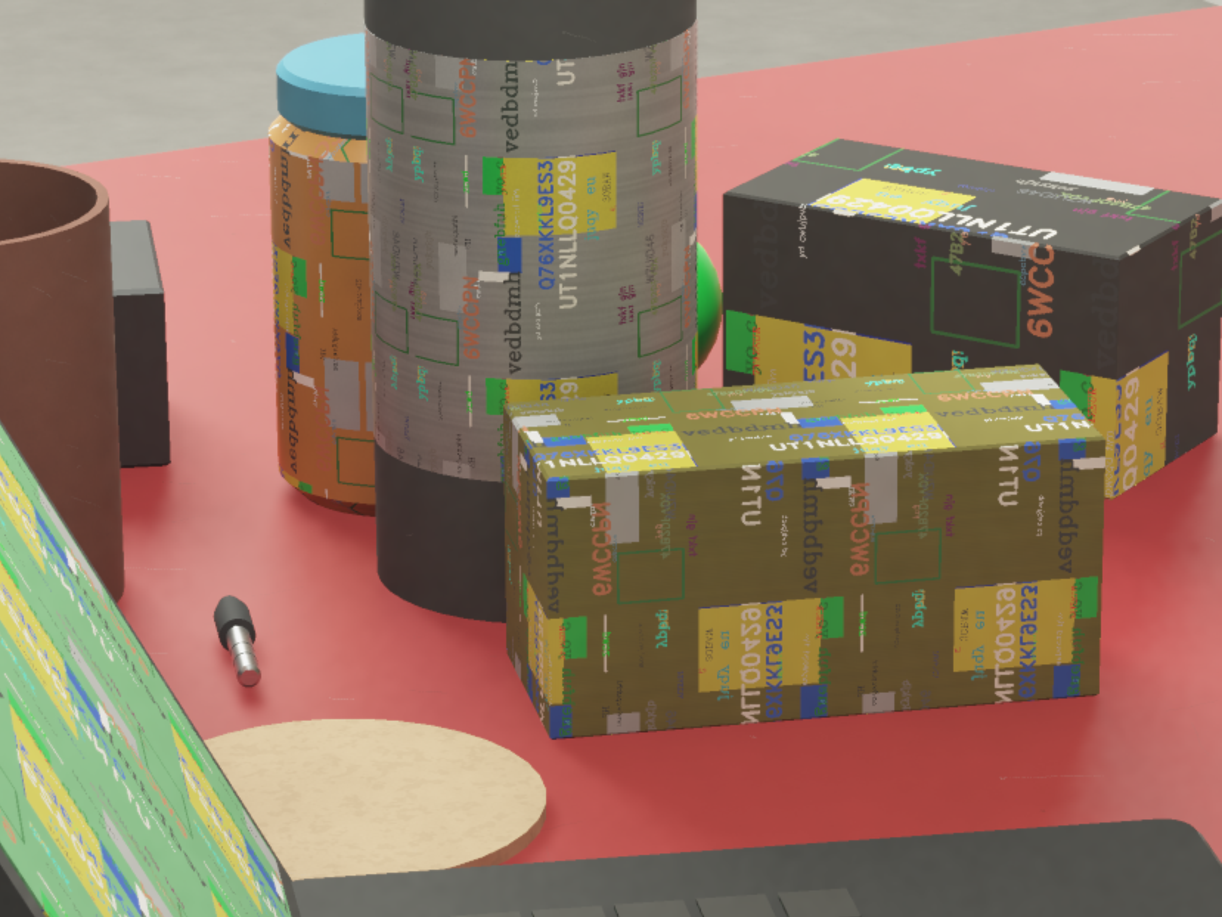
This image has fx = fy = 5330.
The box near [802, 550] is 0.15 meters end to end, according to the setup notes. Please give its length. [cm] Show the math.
Real span: about 15.0 cm (your figure)
There's nothing to calculate: the length is 15.0 cm.
